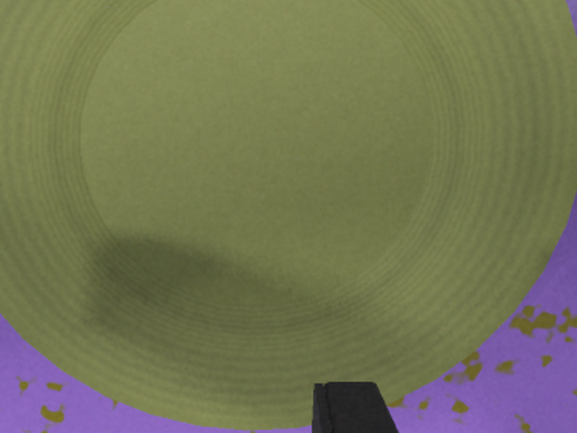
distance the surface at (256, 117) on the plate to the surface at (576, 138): 8 cm
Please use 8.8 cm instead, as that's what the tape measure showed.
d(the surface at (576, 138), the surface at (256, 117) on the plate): 8.8 cm
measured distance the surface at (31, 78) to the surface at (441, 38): 11.2 cm
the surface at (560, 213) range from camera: 22.8 cm
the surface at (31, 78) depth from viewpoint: 20.8 cm
